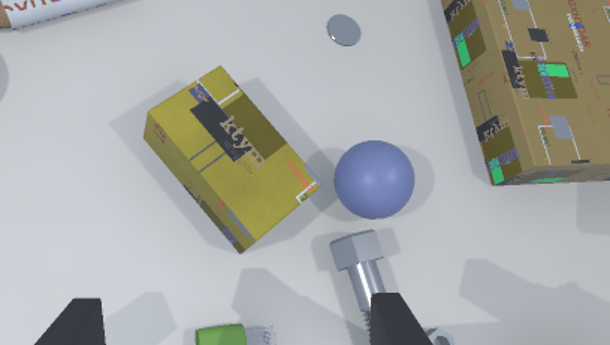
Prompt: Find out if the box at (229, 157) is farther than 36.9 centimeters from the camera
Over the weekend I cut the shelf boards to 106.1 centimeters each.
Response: No.

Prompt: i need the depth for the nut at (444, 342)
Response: Around 28.7 centimeters.

